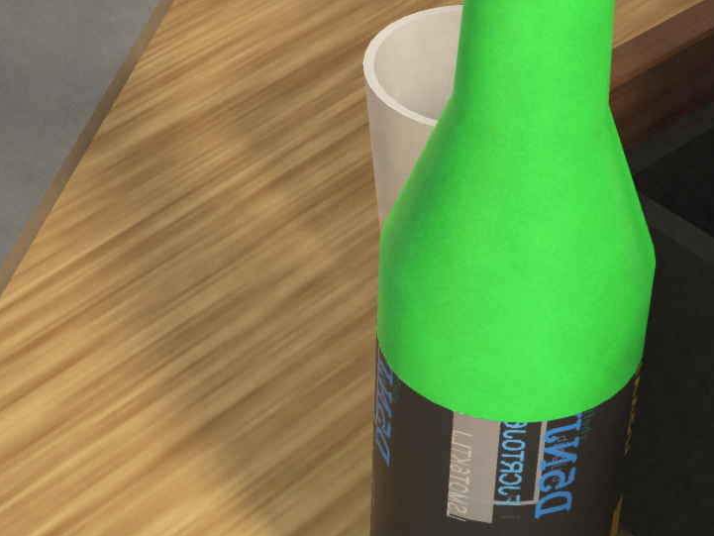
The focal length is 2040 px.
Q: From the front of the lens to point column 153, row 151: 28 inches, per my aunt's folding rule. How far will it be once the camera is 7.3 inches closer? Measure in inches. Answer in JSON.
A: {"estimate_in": 20.7}
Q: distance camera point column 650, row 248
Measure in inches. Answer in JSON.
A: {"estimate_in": 17.5}
